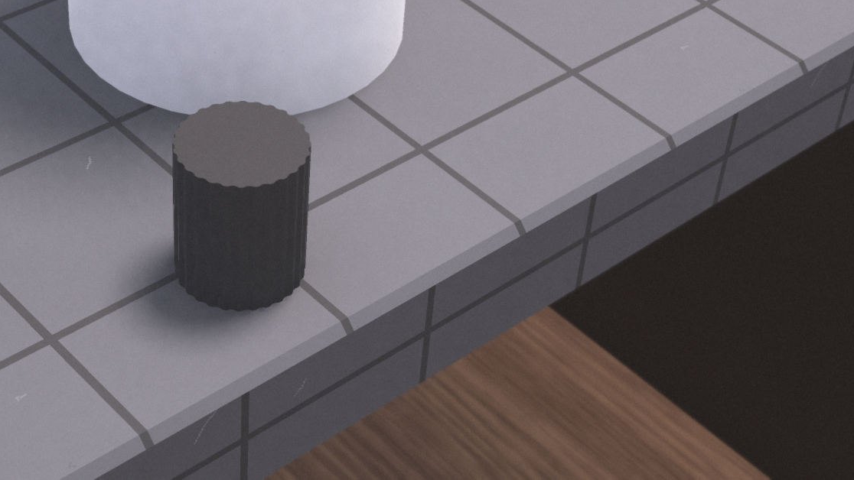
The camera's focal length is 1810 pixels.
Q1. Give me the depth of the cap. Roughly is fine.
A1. 0.31 metres

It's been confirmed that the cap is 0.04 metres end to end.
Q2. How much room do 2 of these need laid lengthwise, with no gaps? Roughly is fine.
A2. 0.08 metres

